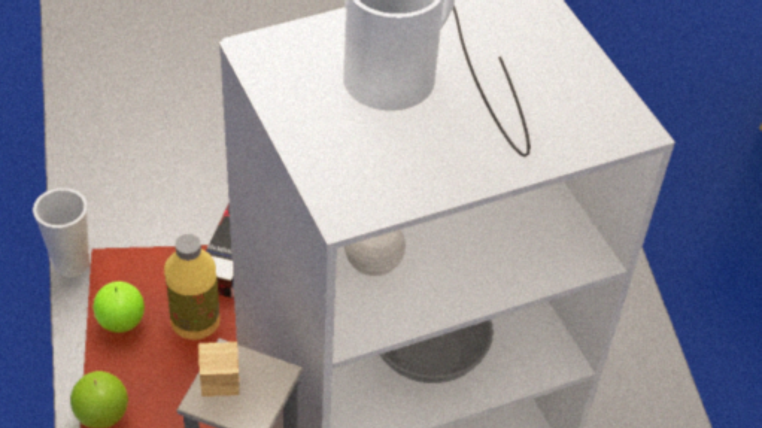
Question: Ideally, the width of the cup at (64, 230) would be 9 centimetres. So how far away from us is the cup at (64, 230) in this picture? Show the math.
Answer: Physical size ≈ 5.5 cm
Endpoints: (41, 233), (86, 231)
Apparent size = √((86 − 41)² + (233 − 231)²) = 45 px
Focal length ≈ 1340 px
Distance from the camera = focal length × physical size / apparent size = 1340 × 5.5 / 45 = 163.8 cm
